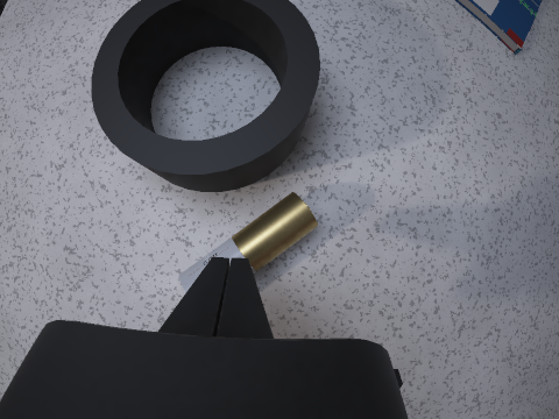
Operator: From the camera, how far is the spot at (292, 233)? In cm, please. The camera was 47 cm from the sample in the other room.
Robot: 15.2 cm
